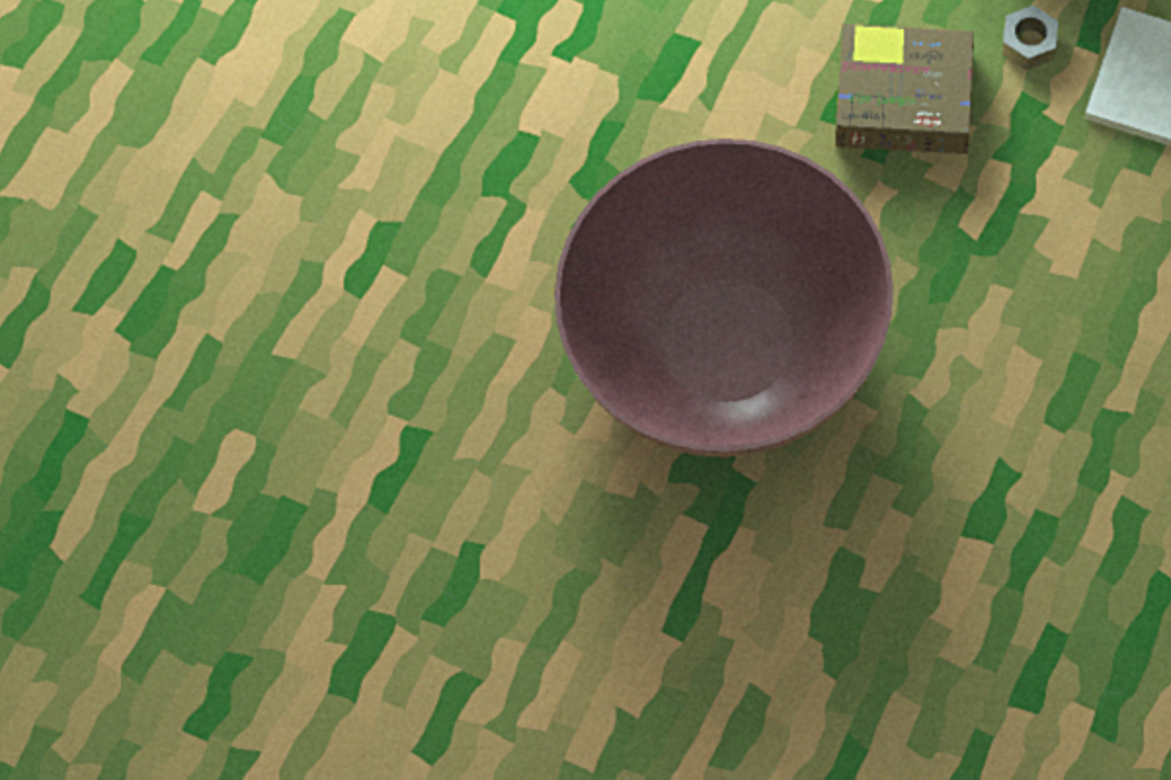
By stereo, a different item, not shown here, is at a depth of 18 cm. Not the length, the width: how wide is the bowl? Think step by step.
Depth ≈ 171.1 cm
Opposite edges: (607, 411), (839, 180)
Size in the image = sqrt((839 - 607)^2 + (411 - 180)^2) = 327 px
Focal length ≈ 2990 px
Actual size = depth * size in the image / focal length = 171.1 * 327 / 2990 = 18.7 cm
